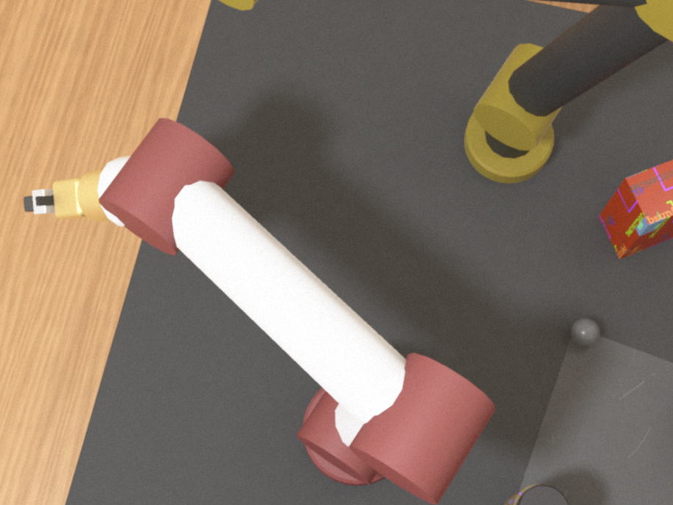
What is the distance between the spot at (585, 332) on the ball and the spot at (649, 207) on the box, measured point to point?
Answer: Approx. 19 cm
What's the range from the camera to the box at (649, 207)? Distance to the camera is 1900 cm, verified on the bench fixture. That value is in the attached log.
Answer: About 148 cm, going by the photo. Is 1900 cm a typo?
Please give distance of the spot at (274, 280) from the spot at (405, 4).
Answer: Approx. 64 cm
